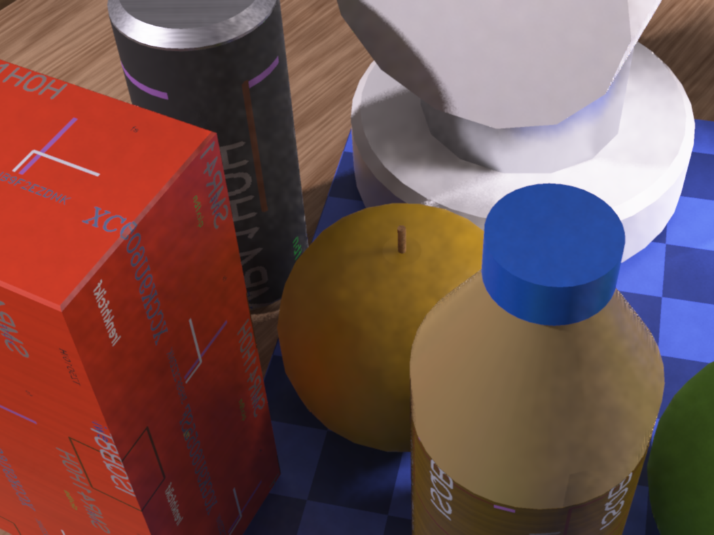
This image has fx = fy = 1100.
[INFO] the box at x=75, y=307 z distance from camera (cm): 23
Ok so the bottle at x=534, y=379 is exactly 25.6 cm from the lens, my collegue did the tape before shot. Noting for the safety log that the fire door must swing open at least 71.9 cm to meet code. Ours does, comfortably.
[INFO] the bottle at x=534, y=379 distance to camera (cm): 25.6
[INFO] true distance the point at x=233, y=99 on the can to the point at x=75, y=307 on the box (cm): 13.9
